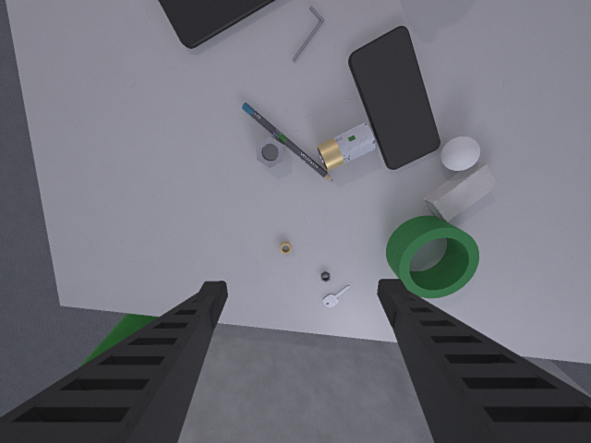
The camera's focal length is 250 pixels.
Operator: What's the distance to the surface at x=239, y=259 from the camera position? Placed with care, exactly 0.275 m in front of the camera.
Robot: I'll go with the given 0.275 m.
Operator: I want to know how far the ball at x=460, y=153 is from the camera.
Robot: Depth: 0.215 m.
